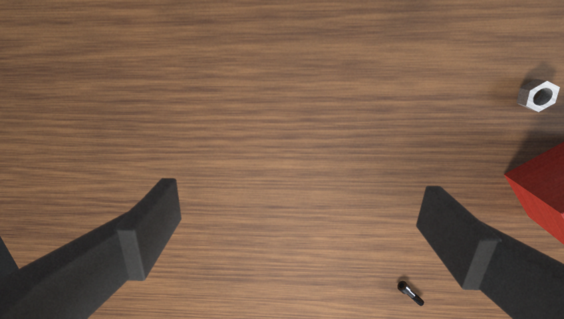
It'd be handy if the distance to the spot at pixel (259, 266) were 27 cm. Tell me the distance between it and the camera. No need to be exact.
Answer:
Estimated at 24 cm.
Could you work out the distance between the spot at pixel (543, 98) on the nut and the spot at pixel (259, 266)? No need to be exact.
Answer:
Around 24 cm, point to point.
